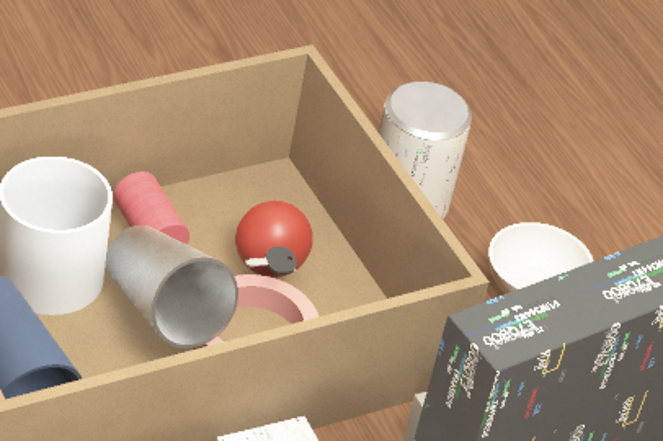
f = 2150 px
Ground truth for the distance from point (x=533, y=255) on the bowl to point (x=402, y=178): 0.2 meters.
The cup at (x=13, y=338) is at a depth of 1.78 meters.
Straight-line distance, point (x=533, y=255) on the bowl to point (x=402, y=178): 0.2 meters.
